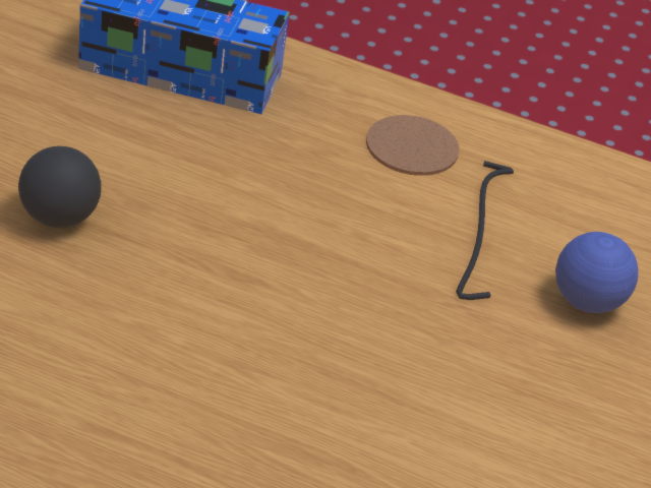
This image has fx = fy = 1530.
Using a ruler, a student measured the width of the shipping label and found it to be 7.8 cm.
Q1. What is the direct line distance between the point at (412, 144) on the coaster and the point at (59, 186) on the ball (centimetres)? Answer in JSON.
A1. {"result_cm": 34.8}

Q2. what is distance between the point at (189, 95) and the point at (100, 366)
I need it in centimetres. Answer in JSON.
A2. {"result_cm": 35.9}

